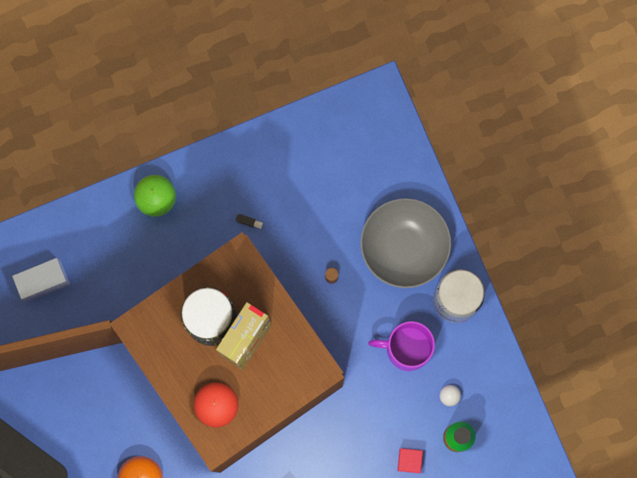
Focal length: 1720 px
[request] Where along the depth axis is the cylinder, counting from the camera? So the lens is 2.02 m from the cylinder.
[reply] 2.02 m
